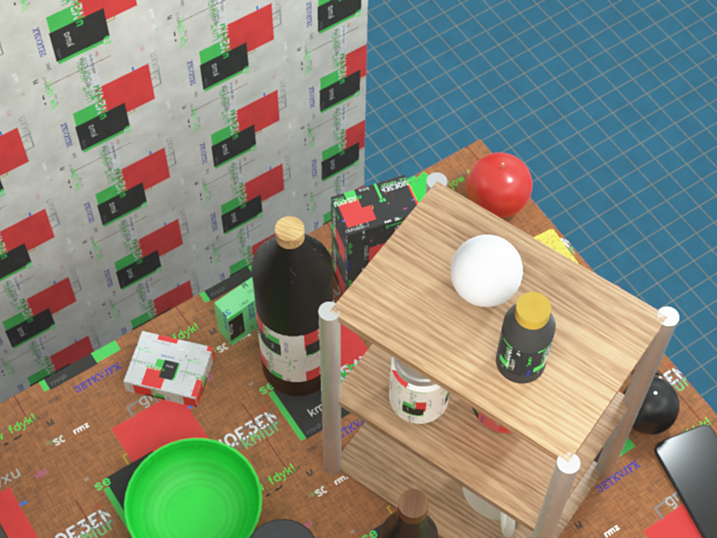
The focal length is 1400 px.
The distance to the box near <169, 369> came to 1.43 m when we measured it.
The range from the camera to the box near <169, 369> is 1.43 m.
